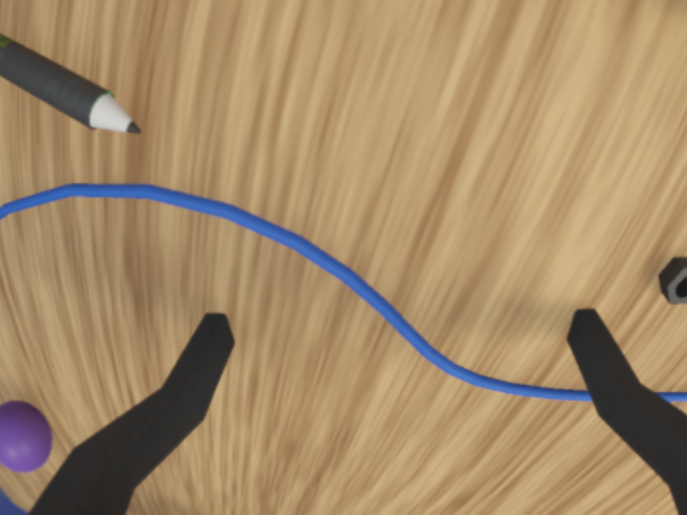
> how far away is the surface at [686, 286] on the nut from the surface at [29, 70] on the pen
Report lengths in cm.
The direct distance between the surface at [29, 70] on the pen and the surface at [686, 286] on the nut works out to 19.5 cm.
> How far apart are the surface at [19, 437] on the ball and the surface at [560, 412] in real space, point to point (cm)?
Straight-line distance, the surface at [19, 437] on the ball to the surface at [560, 412]: 24.9 cm.
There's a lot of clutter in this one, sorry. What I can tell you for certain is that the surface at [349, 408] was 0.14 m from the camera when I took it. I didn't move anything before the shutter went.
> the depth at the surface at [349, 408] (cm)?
Along the camera's viewing axis, the surface at [349, 408] is 14 cm out.
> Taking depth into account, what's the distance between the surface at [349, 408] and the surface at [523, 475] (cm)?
The surface at [349, 408] and the surface at [523, 475] are 8.7 cm apart.
